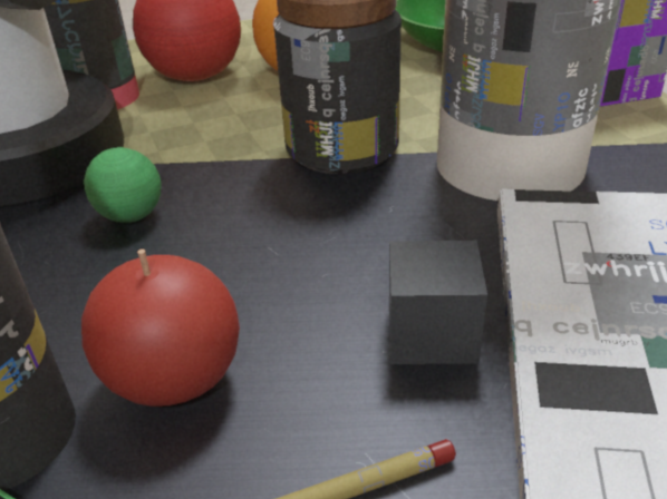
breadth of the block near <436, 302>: 1.5 inches.
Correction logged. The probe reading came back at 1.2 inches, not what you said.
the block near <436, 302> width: 1.2 inches.
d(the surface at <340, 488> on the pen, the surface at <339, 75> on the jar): 7.4 inches.
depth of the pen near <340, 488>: 8 inches.
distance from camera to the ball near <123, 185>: 11.8 inches.
